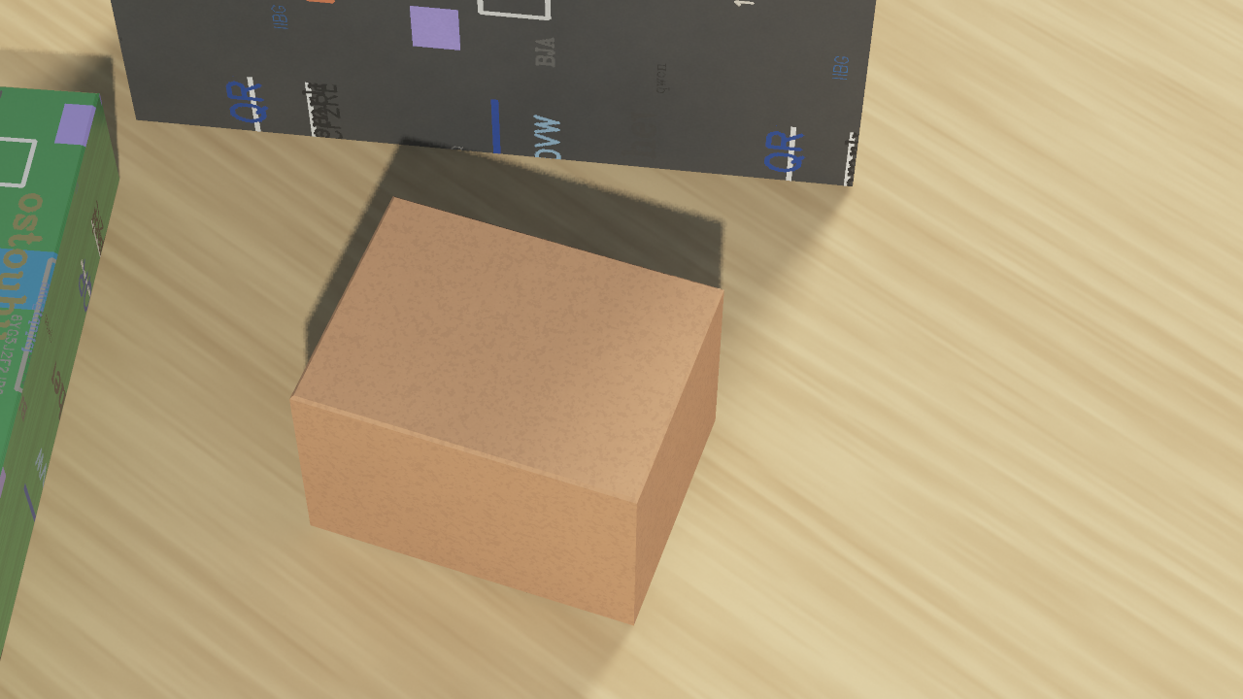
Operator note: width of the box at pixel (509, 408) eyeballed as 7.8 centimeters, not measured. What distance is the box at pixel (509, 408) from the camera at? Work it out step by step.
Real size ~ 10.3 cm
Edges: (317, 345), (697, 463)
Apparent size = sqrt((697 - 317)**2 + (463 - 345)**2) = 398 px
Focal length ~ 2670 px
Distance from the camera = focal length * real size / apparent size = 2670 * 10.3 / 398 = 69.1 cm
